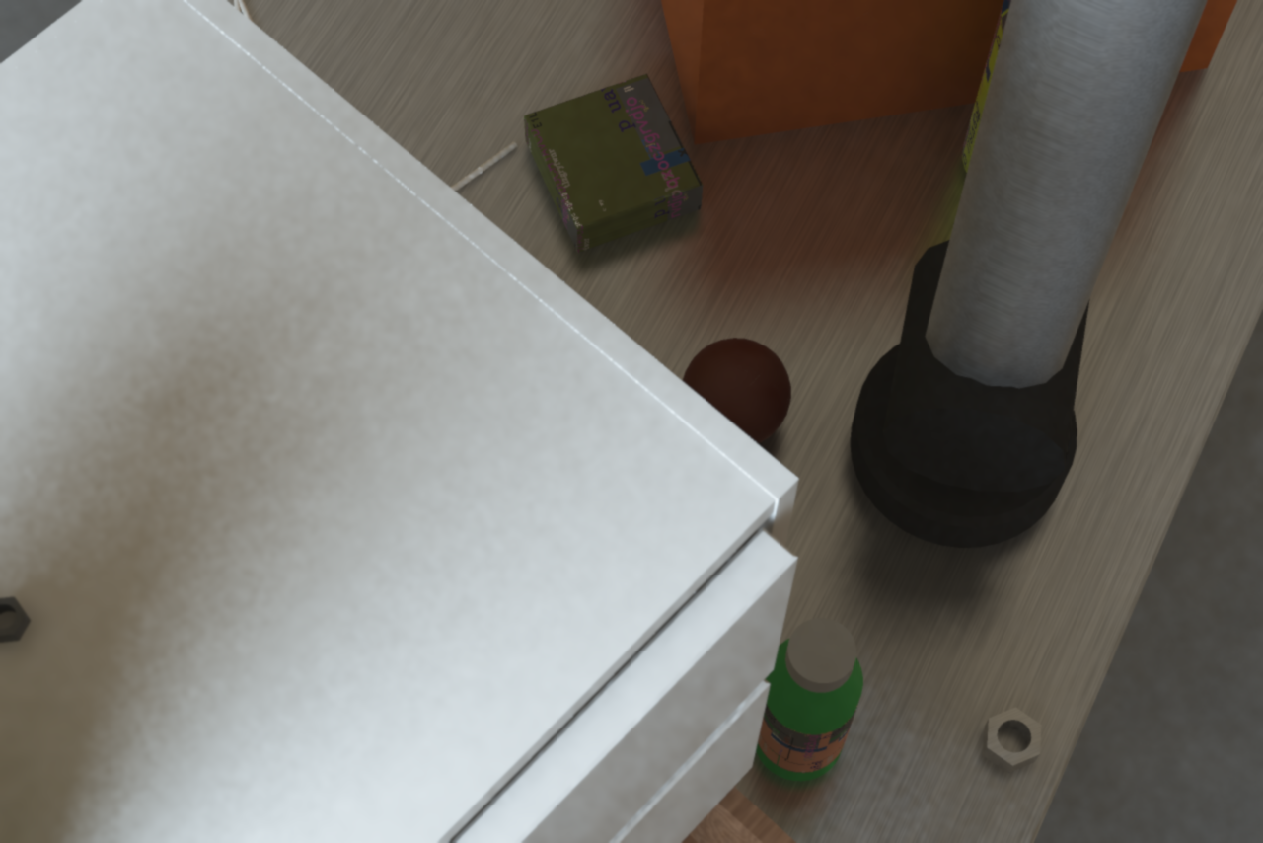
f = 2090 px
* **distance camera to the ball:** 105 centimetres
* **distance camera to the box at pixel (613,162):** 114 centimetres
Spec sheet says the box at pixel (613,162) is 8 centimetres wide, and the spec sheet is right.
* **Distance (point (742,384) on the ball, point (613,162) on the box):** 17 centimetres
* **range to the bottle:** 96 centimetres
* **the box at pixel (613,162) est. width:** 8 centimetres
